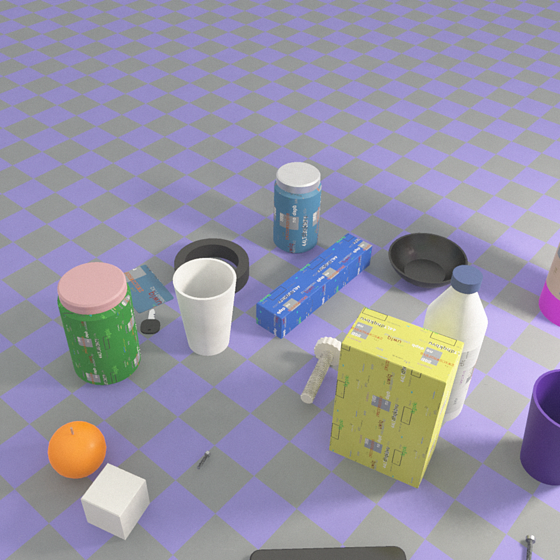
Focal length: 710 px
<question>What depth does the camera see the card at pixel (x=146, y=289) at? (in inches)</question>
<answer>Estimated at 38.9 inches.</answer>
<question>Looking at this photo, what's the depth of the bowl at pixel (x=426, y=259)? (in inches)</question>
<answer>It's roughly 41.1 inches from the lens.</answer>
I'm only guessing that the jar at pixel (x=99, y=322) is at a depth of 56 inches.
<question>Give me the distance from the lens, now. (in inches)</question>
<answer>About 31 inches from the camera.</answer>
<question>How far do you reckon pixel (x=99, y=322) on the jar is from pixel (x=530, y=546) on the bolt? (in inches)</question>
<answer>Roughly 19.8 inches in a straight line.</answer>
